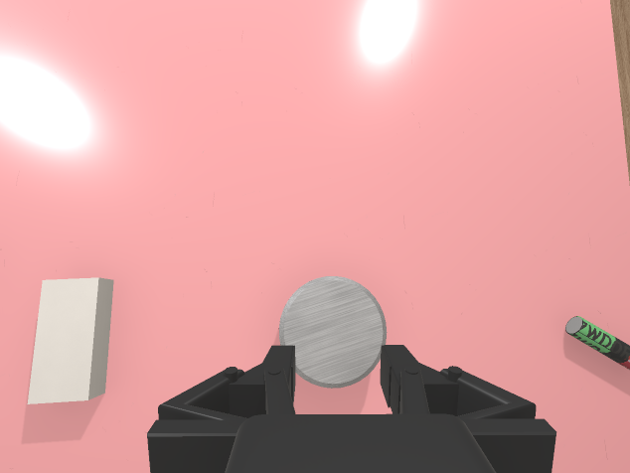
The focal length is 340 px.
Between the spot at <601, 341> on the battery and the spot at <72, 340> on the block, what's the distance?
43.3 cm
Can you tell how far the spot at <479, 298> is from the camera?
Depth: 30.5 cm.
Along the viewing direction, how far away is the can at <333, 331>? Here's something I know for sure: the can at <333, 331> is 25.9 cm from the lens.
Depth: 25.9 cm.
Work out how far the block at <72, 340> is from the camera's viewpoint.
Depth: 26.1 cm.
